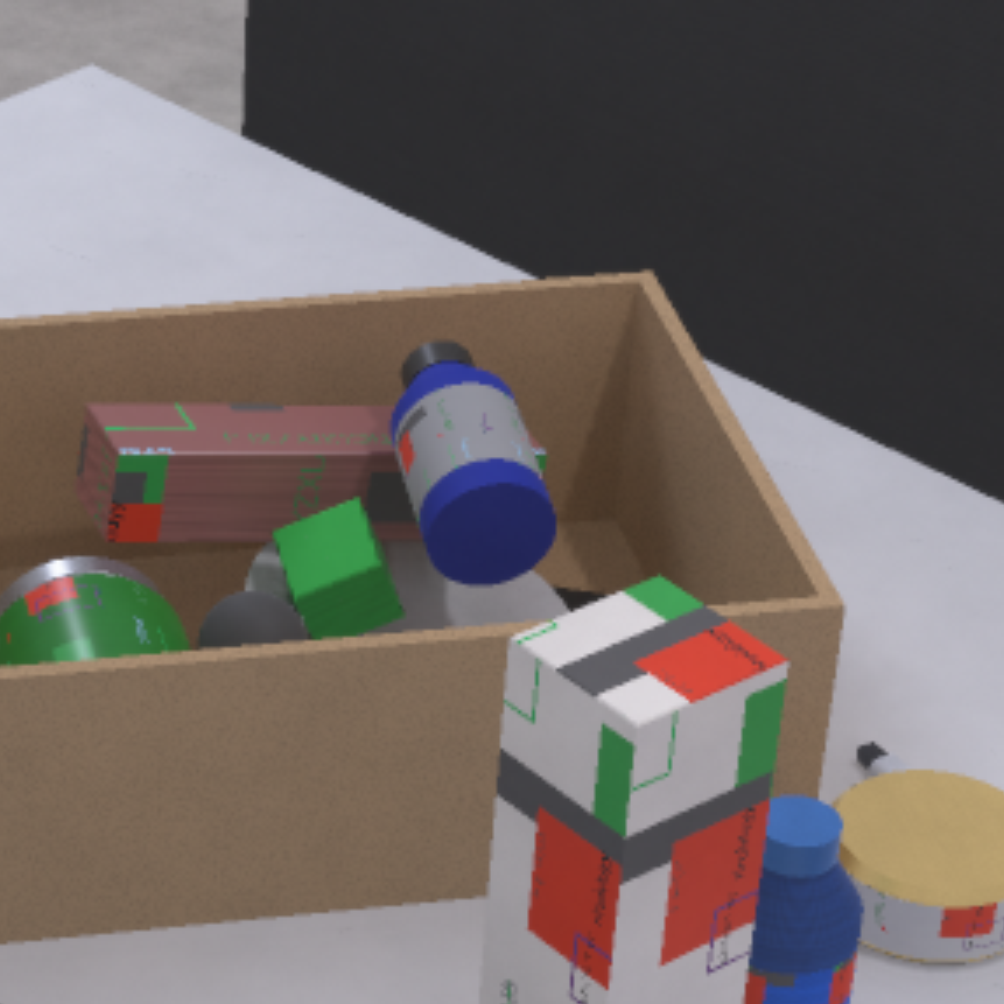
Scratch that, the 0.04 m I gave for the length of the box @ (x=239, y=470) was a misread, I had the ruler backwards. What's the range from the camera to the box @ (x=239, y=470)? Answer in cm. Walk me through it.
Physical span ≈ 13.0 cm
Edges: (78, 472), (400, 472)
Span in the image = 400 - 78 = 322 px
Focal length ≈ 4010 px
Distance = focal length * physical span / span in the image = 4010 * 13.0 / 322 = 161.9 cm
